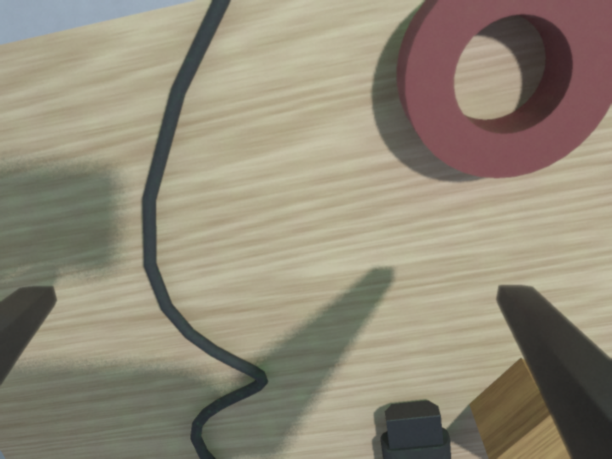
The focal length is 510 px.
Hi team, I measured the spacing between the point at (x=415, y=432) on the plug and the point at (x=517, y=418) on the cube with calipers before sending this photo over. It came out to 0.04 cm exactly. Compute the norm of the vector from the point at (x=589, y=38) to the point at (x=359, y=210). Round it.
Approximately 0.08 m
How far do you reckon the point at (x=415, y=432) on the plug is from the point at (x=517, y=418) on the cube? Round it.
About 0.04 m, going by the photo. Is 0.04 cm a typo?
